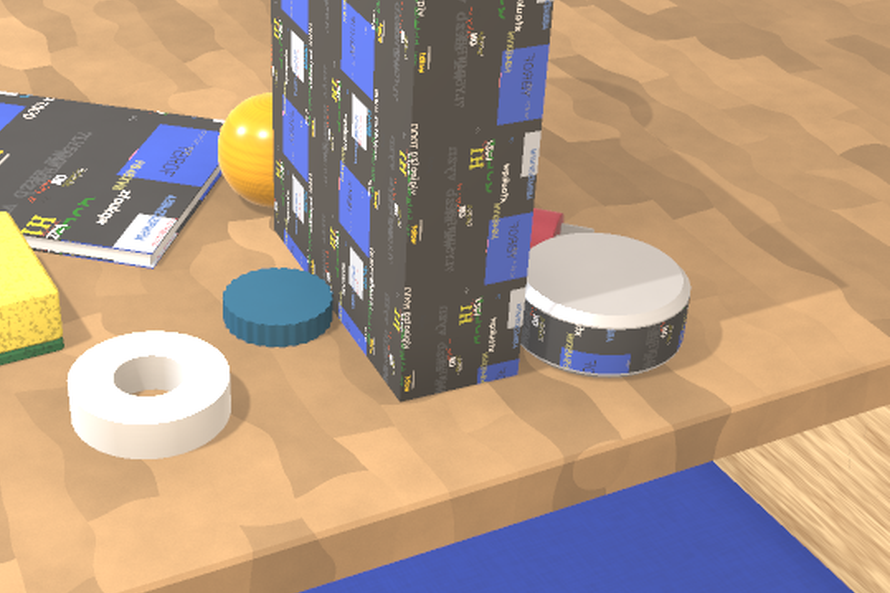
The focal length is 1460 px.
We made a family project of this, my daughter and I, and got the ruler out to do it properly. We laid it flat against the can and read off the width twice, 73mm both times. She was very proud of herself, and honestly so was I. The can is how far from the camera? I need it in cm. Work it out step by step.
Real size ≈ 7.3 cm (as stated)
Opposite edges: (525, 298), (686, 313)
Apparent size = √((686 − 525)² + (313 − 298)²) = 162 px
Depth = focal length × real size / apparent size = 1460 × 7.3 / 162 = 65.8 cm
